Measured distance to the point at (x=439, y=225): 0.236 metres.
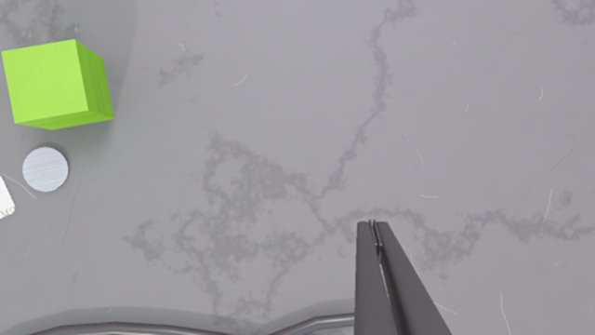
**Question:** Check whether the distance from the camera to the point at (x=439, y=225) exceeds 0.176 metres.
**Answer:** yes

